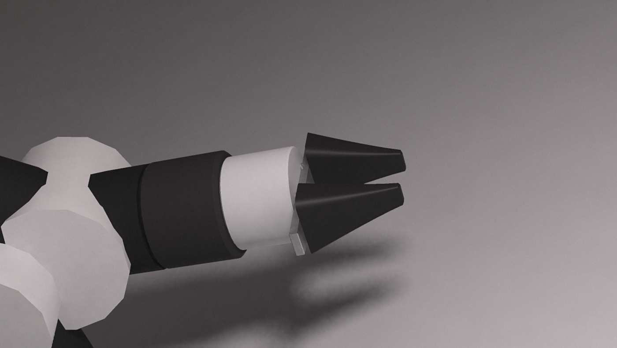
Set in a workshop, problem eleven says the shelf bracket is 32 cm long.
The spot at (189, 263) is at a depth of 77.9 cm.
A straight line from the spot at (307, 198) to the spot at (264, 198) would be 3.2 cm long.
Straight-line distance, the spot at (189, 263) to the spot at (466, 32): 52.7 cm.
